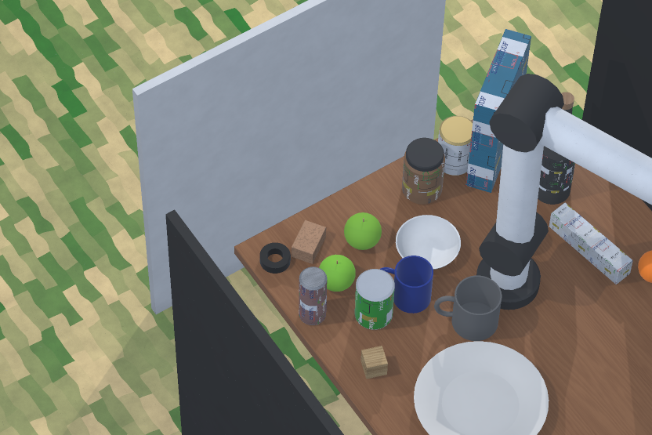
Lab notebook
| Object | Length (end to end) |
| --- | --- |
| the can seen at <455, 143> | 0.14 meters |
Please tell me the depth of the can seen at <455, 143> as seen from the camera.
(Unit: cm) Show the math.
Actual span = 14.0 cm (your figure)
Endpoints: (450, 174), (457, 116)
Span in the image = sqrt((457 - 450)^2 + (174 - 116)^2) = 58 px
Focal length: about 2390 px
Distance = focal length * actual span / span in the image = 2390 * 14.0 / 58 = 576.9 cm
